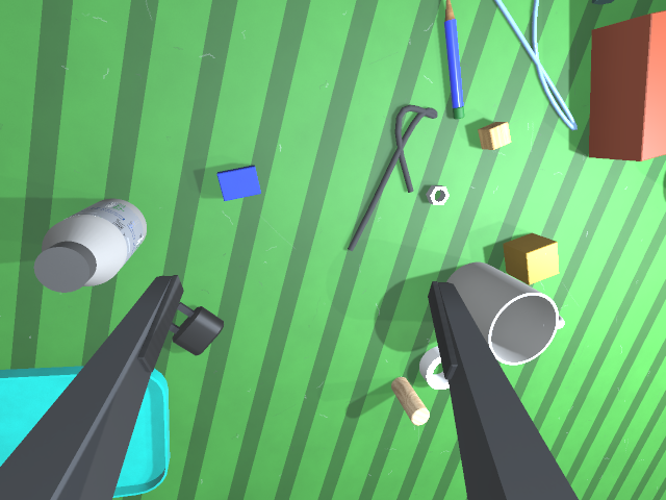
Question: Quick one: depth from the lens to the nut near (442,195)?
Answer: 406 millimeters

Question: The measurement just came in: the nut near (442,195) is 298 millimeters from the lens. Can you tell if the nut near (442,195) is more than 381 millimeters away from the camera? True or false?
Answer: False

